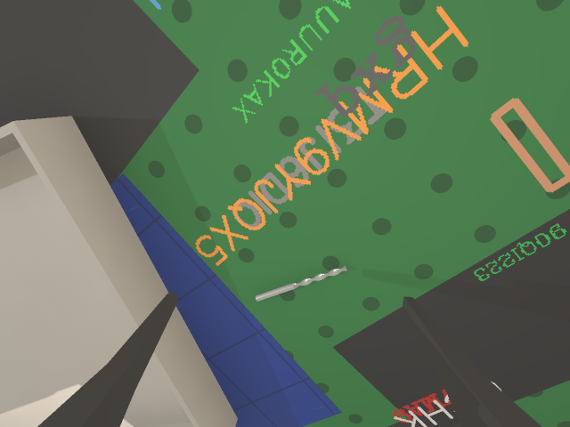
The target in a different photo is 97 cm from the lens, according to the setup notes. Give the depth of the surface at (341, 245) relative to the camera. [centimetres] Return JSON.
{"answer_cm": 16.7}
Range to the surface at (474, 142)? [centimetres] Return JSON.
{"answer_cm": 13.7}
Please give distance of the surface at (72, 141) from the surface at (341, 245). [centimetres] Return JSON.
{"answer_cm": 15.6}
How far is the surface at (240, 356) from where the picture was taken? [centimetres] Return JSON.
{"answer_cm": 21.1}
